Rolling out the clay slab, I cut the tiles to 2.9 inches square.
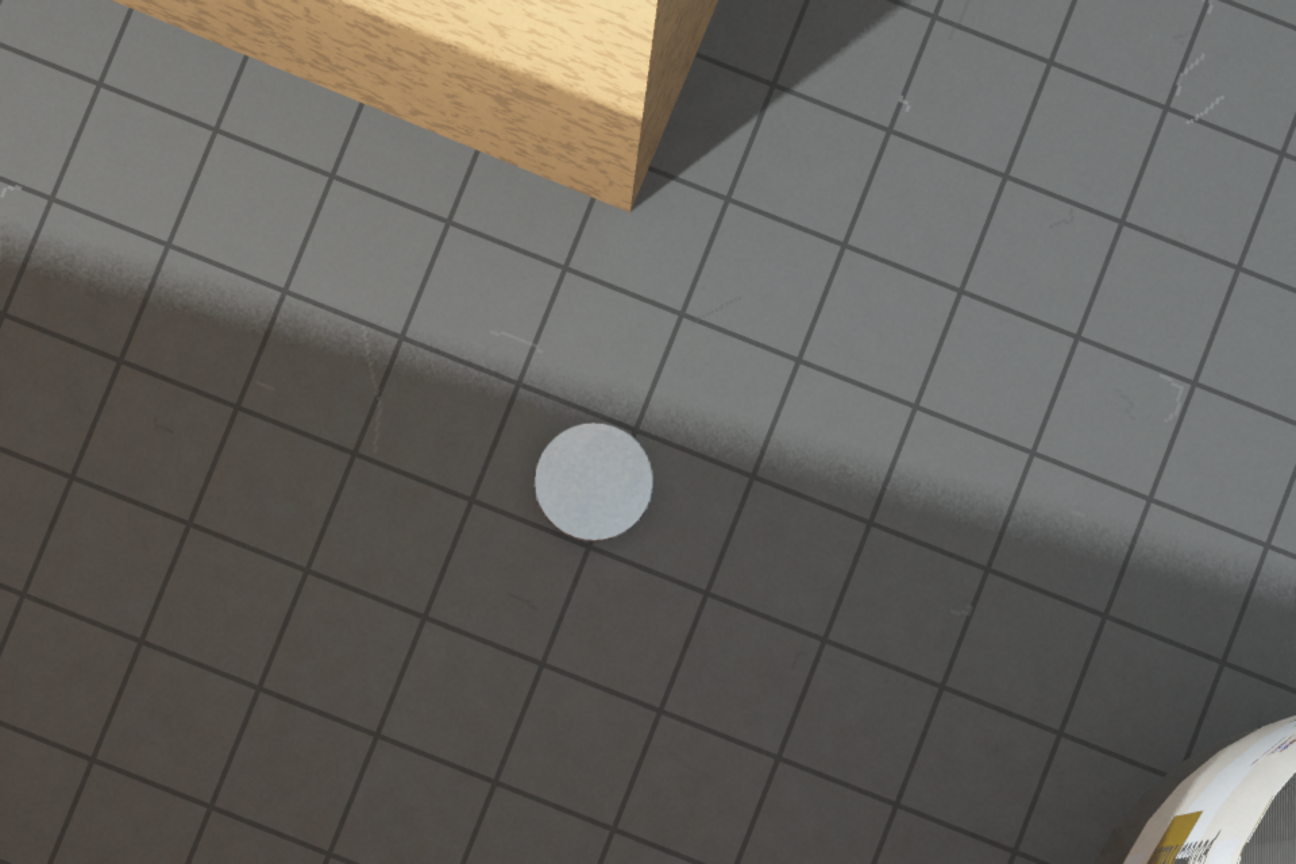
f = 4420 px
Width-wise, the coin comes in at 0.7 inches.
